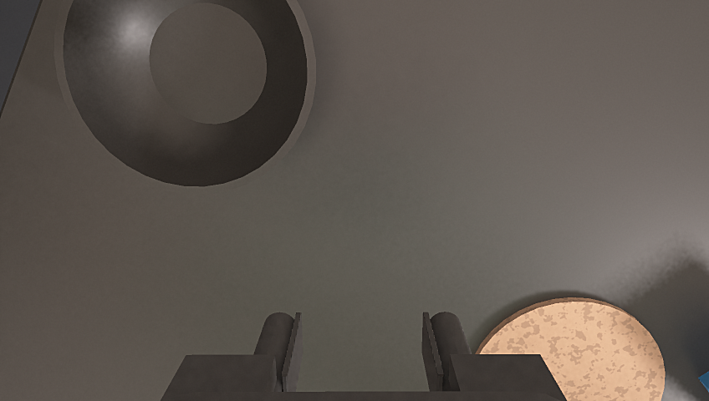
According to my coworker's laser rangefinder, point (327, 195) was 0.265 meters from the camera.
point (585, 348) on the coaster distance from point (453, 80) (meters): 0.158
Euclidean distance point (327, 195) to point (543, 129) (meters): 0.108
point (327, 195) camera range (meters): 0.265
